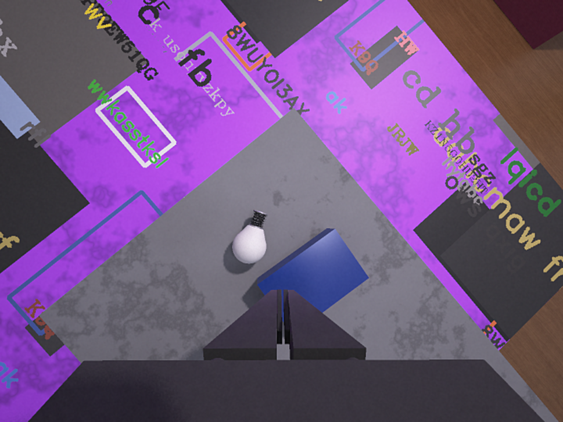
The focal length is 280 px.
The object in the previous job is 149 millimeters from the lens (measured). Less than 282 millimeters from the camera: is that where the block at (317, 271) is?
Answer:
yes
